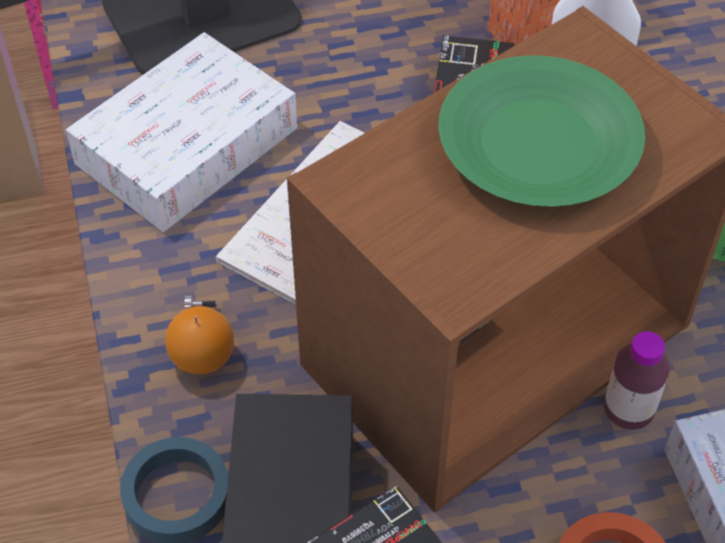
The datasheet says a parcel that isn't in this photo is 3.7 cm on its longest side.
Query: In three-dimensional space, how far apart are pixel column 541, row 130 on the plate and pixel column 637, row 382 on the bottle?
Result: About 26.8 cm.
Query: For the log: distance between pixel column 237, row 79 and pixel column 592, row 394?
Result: About 54.6 cm.
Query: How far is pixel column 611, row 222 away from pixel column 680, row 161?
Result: About 9.5 cm.
